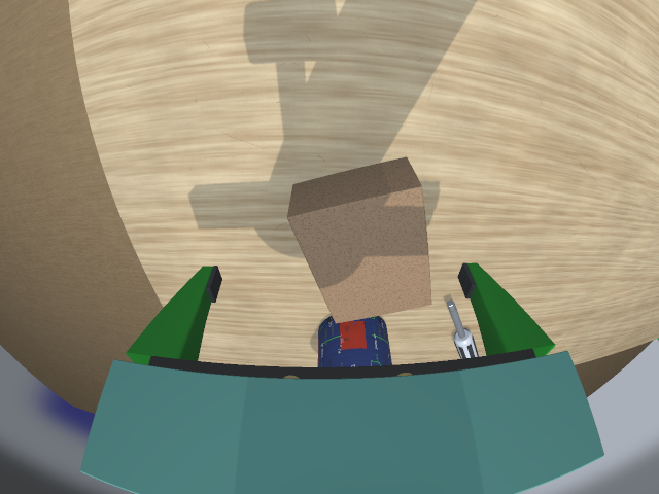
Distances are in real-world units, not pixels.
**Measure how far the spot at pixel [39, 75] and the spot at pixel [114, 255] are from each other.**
92.6 cm

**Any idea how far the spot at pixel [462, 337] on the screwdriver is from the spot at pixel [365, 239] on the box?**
21.3 cm

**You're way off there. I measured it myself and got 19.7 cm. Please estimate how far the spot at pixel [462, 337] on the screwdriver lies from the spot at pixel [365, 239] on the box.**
19.7 cm

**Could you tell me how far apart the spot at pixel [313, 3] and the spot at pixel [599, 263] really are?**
36.6 cm

